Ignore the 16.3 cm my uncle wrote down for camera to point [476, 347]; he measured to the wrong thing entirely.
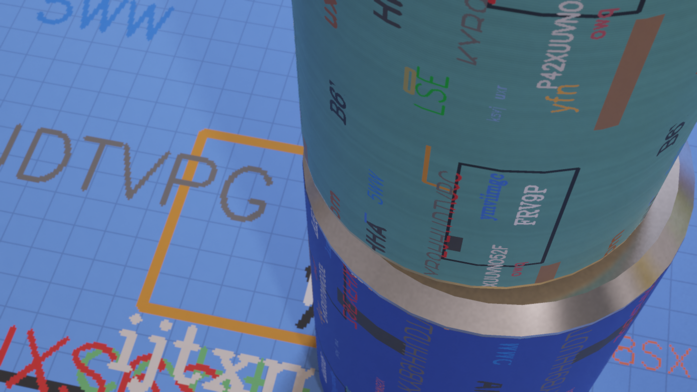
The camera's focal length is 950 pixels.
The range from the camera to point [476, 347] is 16.7 cm.
